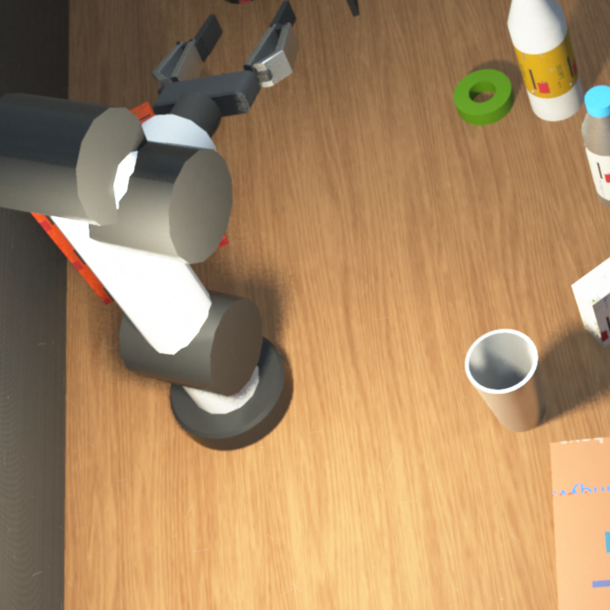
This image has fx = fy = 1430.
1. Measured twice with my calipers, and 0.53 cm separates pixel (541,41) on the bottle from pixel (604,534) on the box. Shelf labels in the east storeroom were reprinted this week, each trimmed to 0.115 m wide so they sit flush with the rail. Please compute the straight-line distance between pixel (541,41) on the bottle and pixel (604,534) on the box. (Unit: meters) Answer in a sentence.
I think there's been a mix-up: it looks like 0.53 m, not 0.53 cm.
